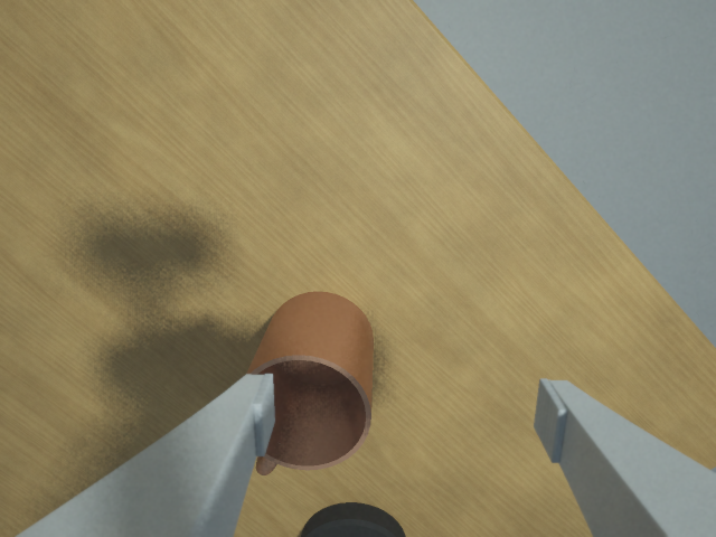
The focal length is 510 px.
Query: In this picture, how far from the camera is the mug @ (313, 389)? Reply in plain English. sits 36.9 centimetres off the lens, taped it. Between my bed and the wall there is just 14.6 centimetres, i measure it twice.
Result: In camera coordinates, the mug @ (313, 389) has a depth of 36.9 centimetres.
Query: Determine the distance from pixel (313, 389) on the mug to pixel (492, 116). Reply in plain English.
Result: Between pixel (313, 389) on the mug and pixel (492, 116), the distance is 22.1 centimetres.
